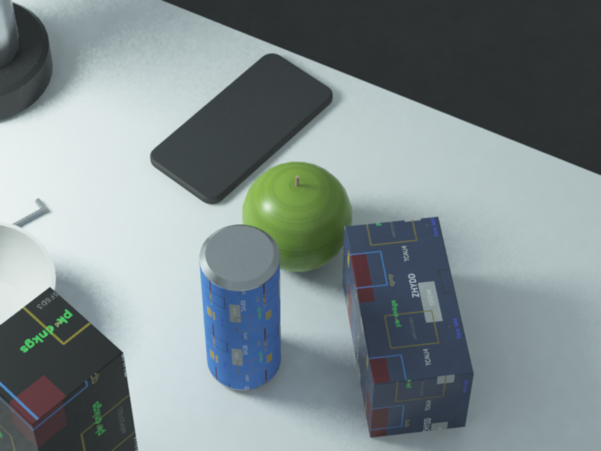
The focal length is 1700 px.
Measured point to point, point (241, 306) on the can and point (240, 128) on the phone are 10.2 inches apart.
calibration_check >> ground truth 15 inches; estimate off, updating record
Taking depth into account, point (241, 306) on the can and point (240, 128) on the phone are 15 inches apart.
